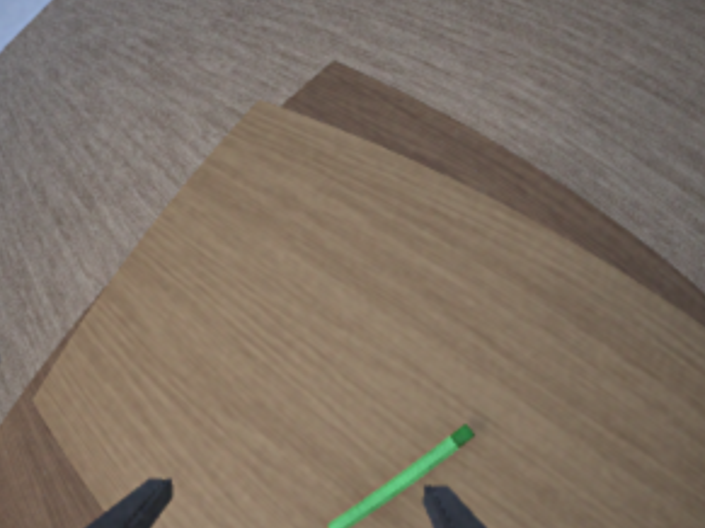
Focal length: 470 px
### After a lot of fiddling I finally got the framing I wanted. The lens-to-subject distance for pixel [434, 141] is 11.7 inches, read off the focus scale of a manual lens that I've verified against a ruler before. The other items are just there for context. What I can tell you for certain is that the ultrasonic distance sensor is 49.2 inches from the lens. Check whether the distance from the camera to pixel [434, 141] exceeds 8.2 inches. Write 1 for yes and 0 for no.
1

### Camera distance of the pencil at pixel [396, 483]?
8.2 inches

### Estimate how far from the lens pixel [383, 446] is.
8.8 inches

